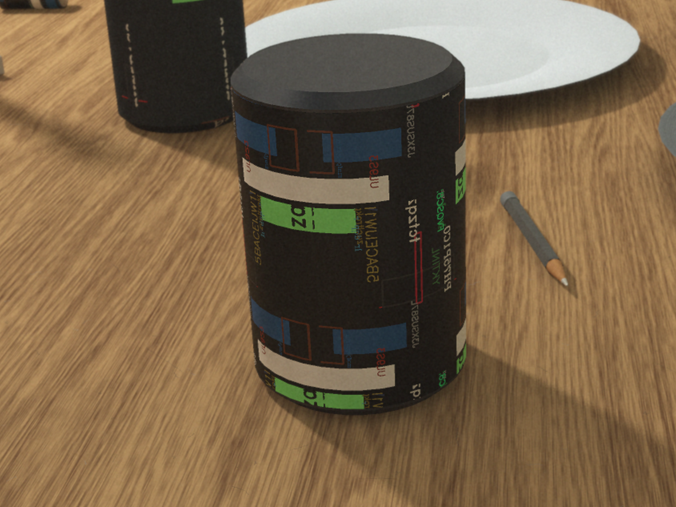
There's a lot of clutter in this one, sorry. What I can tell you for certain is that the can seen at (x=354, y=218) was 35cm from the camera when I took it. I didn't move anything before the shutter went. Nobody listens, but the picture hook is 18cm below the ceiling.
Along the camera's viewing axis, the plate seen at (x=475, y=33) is 79cm out.
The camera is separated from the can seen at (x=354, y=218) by 35cm.
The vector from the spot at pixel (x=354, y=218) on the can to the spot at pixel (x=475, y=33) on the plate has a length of 46cm.
